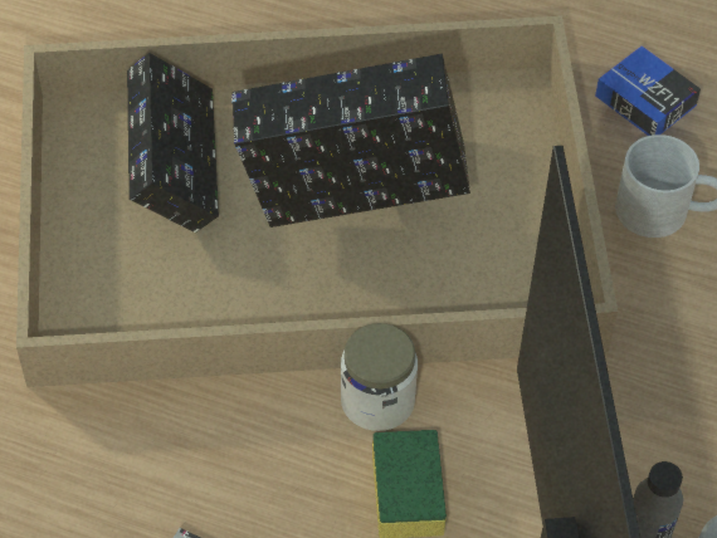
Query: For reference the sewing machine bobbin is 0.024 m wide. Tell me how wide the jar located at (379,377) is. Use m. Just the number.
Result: 0.07
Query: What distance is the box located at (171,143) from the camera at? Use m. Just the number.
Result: 1.93
